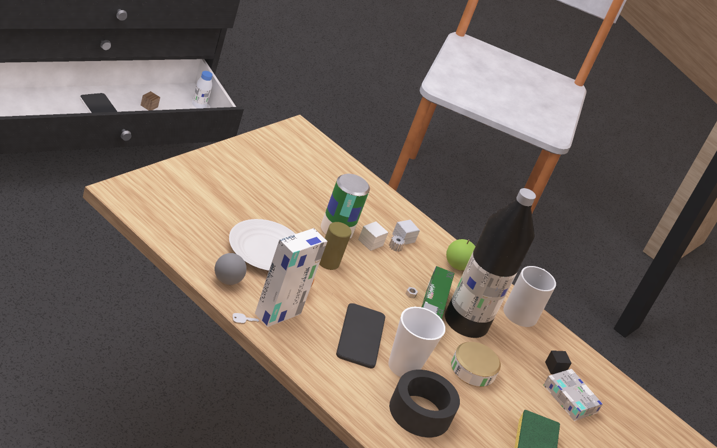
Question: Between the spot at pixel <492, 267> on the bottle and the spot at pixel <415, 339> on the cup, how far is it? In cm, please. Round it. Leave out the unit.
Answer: 21

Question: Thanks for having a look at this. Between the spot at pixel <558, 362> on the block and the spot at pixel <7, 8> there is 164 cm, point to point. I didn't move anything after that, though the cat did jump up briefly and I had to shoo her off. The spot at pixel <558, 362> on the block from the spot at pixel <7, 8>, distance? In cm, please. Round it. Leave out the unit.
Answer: 164

